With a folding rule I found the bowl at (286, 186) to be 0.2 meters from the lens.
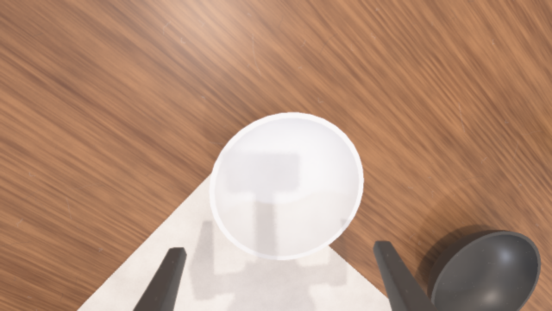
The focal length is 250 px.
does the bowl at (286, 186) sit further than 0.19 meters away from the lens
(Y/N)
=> Y
